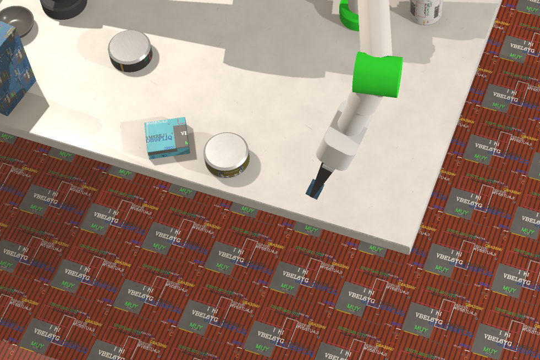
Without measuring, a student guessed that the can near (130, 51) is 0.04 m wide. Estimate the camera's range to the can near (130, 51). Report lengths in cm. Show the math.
Real size ≈ 8.4 cm
Endpoints: (109, 56), (151, 46)
Size in pixels = sqrt((151 - 109)^2 + (56 - 46)^2) = 43 px
Focal length ≈ 1220 px
Distance from the camera = focal length * real size / size in pixels = 1220 * 8.4 / 43 = 238.3 cm
